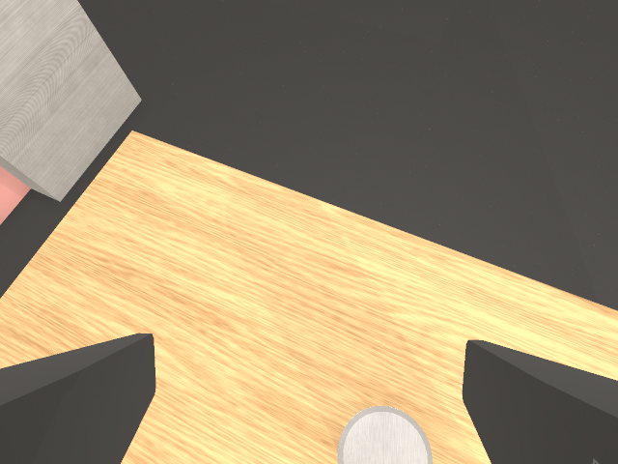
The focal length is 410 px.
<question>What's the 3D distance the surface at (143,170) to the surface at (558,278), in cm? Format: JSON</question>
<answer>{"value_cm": 130.3}</answer>
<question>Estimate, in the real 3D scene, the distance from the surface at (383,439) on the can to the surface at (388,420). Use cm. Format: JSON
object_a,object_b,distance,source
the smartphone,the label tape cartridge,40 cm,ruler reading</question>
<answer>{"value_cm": 1.3}</answer>
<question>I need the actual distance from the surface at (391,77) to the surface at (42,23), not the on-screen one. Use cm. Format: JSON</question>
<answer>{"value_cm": 129.2}</answer>
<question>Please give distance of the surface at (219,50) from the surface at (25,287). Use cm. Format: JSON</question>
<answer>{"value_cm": 170.3}</answer>
